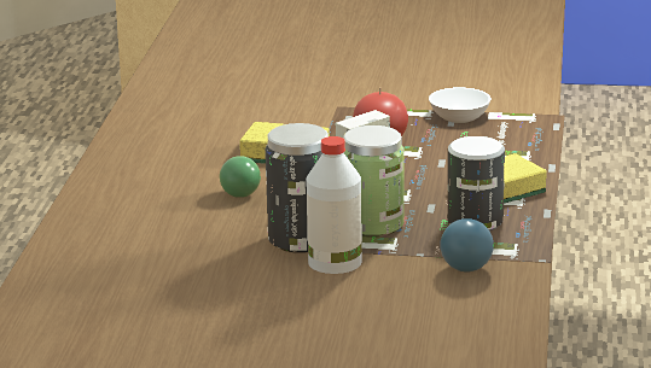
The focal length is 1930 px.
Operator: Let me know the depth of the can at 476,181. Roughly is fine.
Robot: That's 2.5m.
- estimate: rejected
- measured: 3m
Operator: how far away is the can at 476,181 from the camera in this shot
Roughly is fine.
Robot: Depth: 3m.
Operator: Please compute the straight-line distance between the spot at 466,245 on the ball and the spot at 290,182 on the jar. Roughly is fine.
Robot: 0.3m
